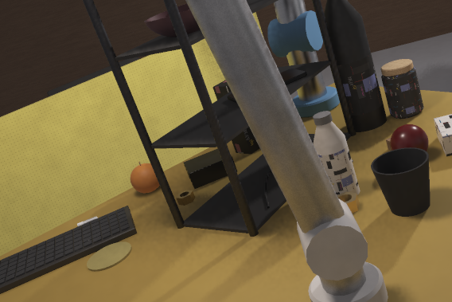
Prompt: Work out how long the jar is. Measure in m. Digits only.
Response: 0.122

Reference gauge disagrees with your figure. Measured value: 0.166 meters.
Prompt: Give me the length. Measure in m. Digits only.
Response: 0.166

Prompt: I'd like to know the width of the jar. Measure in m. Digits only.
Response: 0.095

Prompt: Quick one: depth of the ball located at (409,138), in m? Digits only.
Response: 1.328

